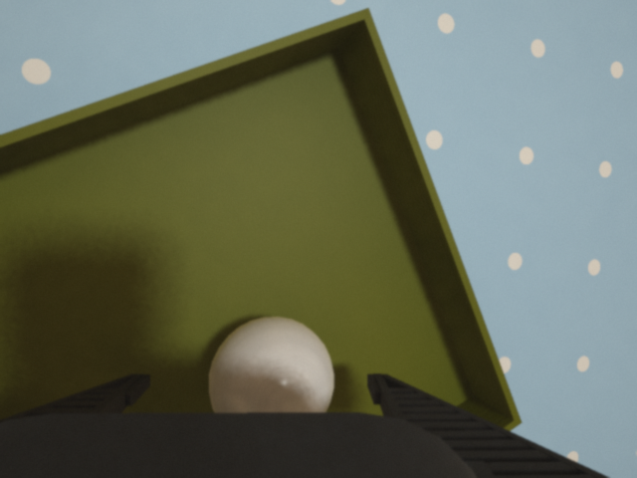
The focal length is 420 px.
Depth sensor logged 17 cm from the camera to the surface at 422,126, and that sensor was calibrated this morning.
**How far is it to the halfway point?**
That would be 8.5 cm.

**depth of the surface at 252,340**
Depth: 12.2 cm.

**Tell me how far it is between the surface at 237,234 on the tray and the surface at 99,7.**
I get 8.5 cm.

